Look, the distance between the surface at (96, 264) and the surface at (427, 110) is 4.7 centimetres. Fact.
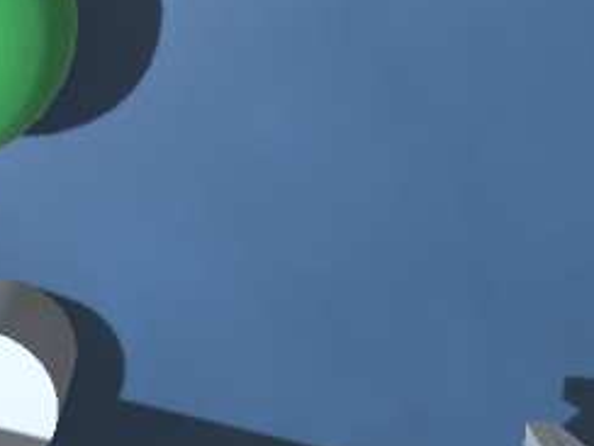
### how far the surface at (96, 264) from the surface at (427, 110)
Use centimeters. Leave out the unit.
4.7

